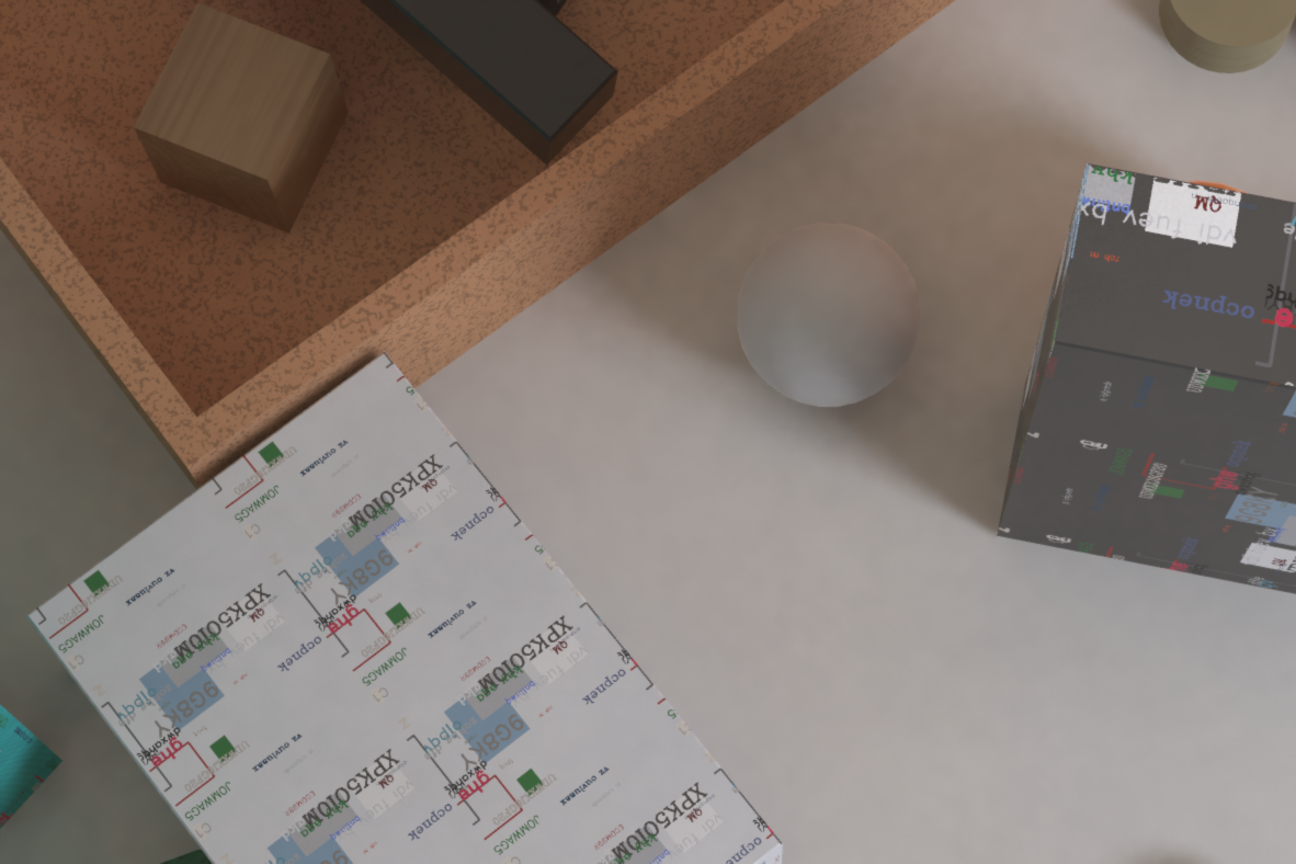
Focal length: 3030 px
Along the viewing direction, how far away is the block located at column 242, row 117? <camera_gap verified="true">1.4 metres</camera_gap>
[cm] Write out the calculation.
Depth = 140.0 cm (given)
Answer: 140.0 cm
